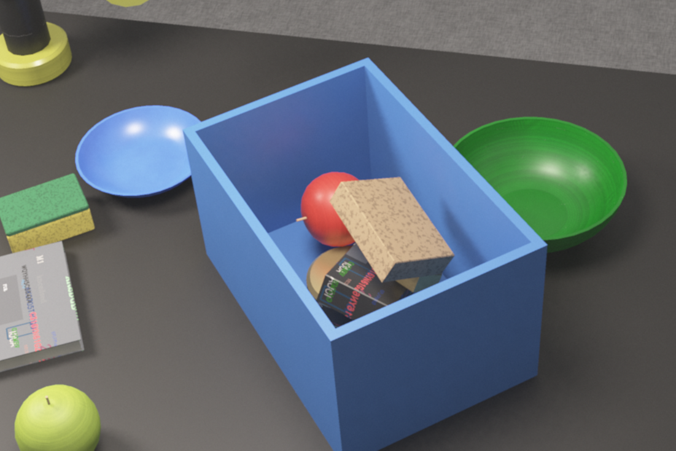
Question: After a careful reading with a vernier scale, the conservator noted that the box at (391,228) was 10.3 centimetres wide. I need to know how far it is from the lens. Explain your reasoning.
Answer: Actual size ≈ 10.3 cm (from the question)
Endpoints: (359, 180), (423, 276)
Size in pixels = √((423 - 359)² + (276 - 180)²) = 115 px
Focal length ≈ 1240 px
Depth = focal length · actual size / size in pixels = 1240 · 10.3 / 115 = 111.1 cm
